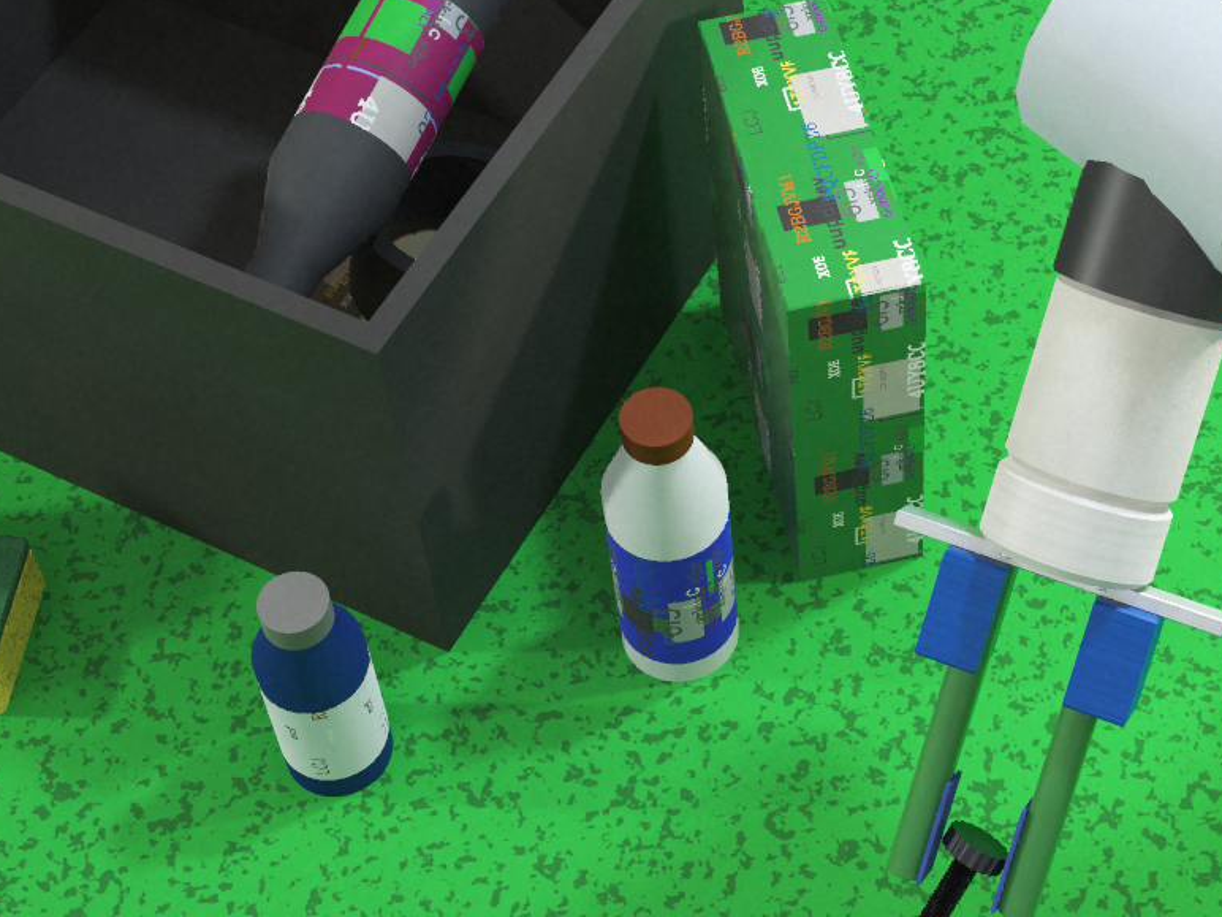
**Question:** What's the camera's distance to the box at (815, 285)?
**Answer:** 43.5 inches

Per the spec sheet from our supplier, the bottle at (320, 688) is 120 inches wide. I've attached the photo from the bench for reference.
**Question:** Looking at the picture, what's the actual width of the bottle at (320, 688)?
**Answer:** 120 inches can't be right. It looks like about 1.9 inches.

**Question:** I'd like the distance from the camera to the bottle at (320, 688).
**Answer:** 44.7 inches

